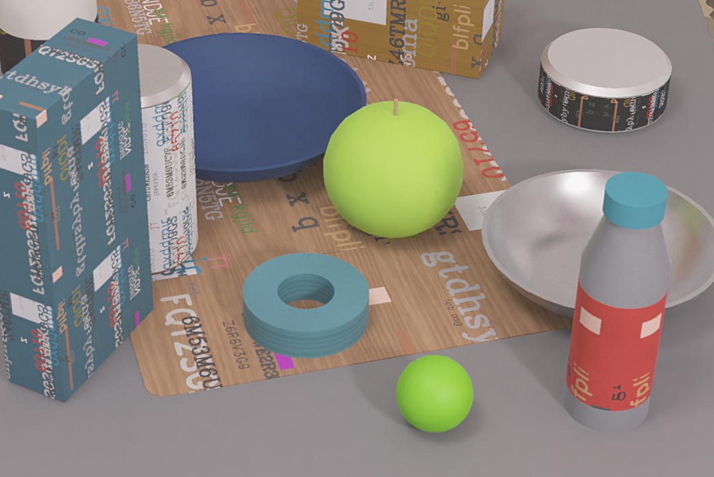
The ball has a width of 3.9 cm.
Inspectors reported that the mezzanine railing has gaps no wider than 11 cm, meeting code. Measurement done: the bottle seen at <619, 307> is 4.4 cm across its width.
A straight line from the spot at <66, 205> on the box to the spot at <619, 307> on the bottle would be 28.1 cm long.
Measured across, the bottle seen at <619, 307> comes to 4.4 cm.
